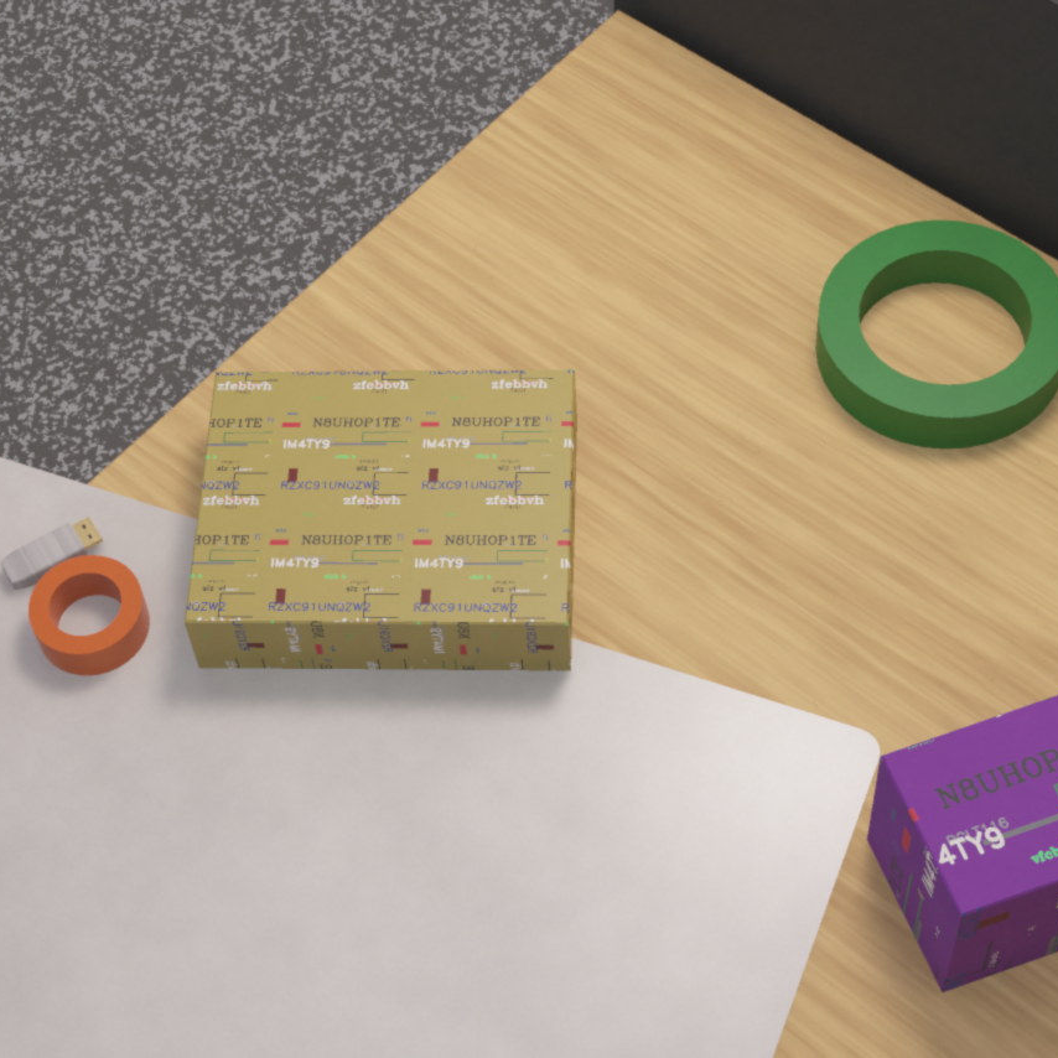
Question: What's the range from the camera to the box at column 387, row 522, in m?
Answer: 1.03 metres

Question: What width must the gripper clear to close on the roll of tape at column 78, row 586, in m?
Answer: 0.049 metres

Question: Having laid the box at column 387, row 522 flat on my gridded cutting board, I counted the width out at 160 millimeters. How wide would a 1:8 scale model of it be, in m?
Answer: 0.02 metres

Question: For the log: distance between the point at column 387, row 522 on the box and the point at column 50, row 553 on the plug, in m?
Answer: 0.156 metres

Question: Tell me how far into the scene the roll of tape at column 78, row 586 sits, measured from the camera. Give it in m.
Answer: 1.05 metres

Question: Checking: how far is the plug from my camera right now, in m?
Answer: 1.062 metres

